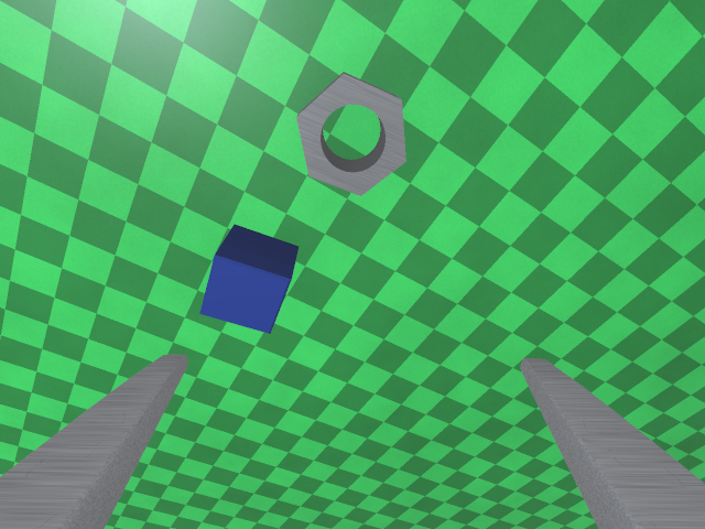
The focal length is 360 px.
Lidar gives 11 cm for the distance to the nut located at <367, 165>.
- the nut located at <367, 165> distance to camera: 11 cm
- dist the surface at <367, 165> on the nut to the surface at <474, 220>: 5 cm
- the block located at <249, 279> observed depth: 11.5 cm
